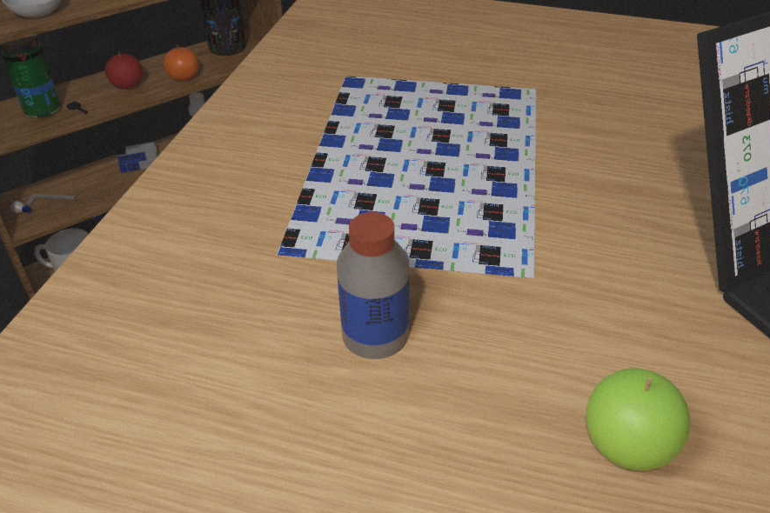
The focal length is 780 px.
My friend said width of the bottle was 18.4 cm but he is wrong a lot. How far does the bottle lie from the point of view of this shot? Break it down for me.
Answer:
Real size ≈ 4.8 cm
Opposite edges: (338, 285), (409, 285)
Size in pixels = 409 − 338 = 71 px
Distance from the camera = focal length × real size ÷ size in pixels = 780 × 4.8 ÷ 71 = 52.7 cm
